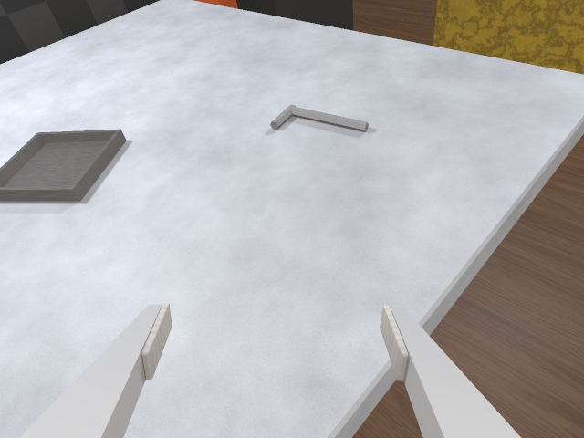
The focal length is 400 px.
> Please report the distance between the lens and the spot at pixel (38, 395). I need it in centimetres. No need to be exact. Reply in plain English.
It's roughly 21cm from the lens.
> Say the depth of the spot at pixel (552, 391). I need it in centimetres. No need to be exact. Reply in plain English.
Estimated at 97cm.
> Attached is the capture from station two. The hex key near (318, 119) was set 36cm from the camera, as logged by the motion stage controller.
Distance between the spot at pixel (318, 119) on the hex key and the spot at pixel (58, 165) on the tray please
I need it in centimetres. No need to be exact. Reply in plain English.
It comes to 24cm.
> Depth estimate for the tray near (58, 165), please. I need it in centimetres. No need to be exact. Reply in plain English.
37cm.
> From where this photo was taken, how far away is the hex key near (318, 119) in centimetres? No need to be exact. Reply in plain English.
The depth is 36cm.
